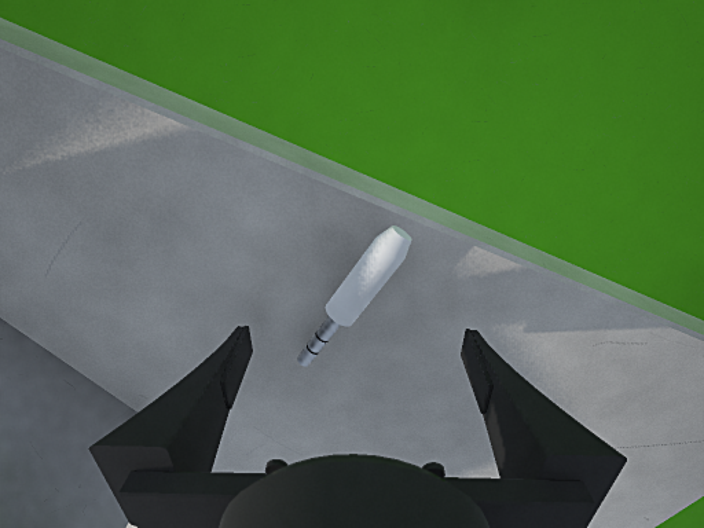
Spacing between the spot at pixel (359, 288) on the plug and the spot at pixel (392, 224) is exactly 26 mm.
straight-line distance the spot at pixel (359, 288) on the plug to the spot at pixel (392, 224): 26 mm
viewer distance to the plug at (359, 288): 129 mm
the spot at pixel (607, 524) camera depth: 226 mm
